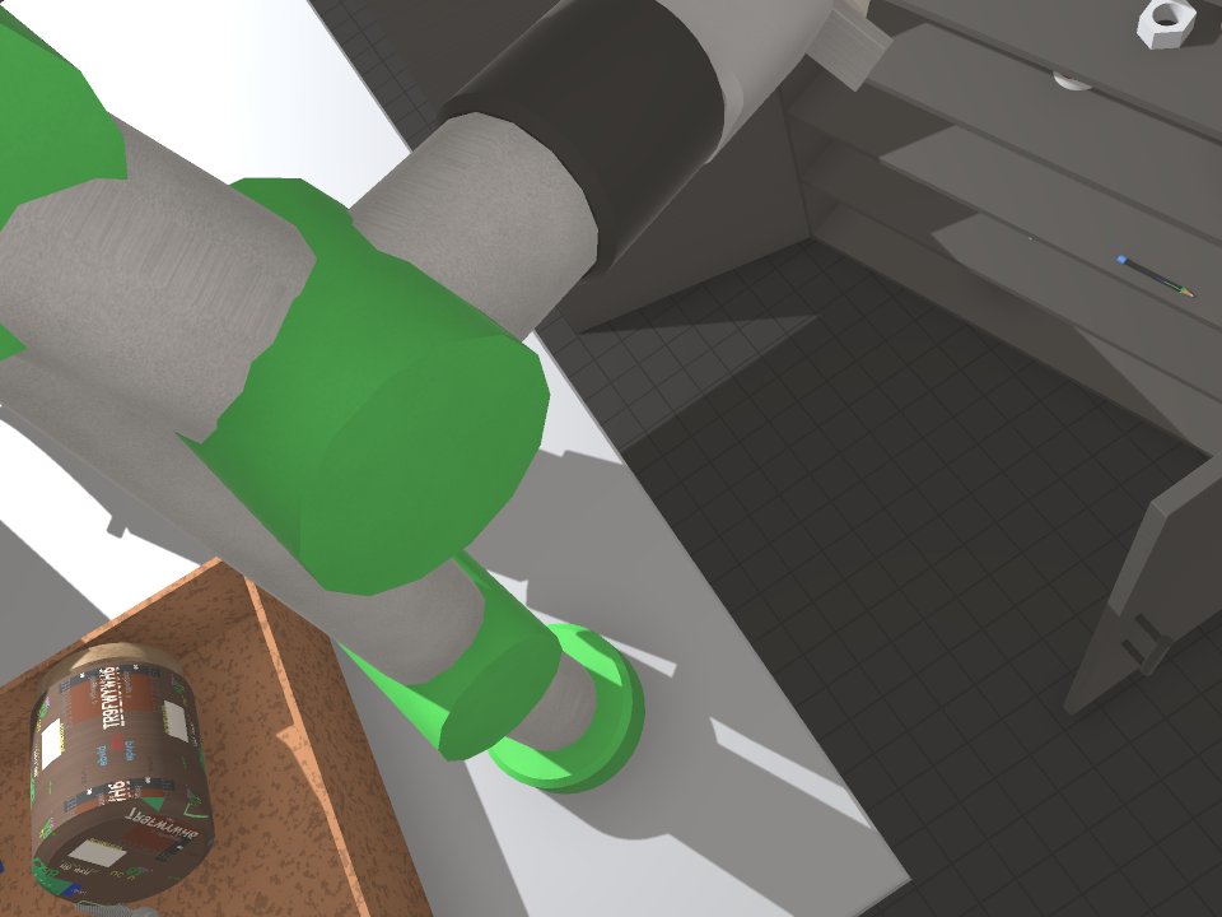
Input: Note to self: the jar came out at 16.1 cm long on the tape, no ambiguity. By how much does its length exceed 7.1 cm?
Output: 9 cm.
